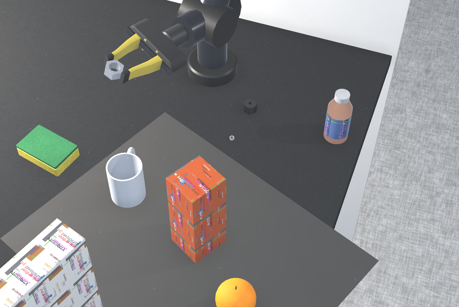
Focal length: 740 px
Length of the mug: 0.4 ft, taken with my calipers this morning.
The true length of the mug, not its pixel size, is 0.4 ft.
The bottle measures 0.2 ft across.
